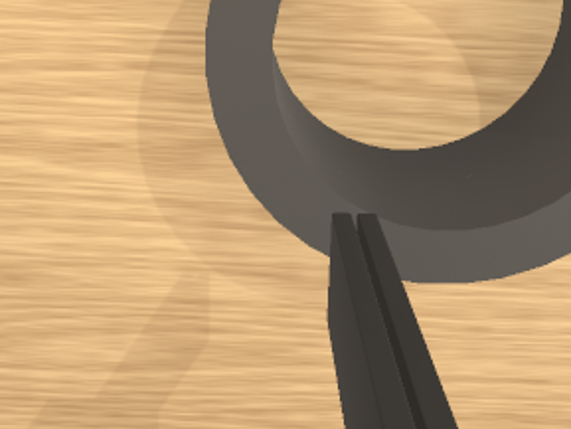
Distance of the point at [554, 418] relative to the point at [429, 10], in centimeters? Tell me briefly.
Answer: Somewhere around 14 cm.
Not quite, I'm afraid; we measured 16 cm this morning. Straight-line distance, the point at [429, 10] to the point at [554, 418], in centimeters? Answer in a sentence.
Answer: That's given as 16 cm.
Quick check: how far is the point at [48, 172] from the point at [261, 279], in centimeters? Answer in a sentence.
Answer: I get 7.9 cm.
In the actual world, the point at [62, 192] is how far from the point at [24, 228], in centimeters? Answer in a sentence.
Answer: I get 1.9 cm.
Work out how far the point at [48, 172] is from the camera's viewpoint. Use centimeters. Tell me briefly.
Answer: 22.5 cm from the camera.
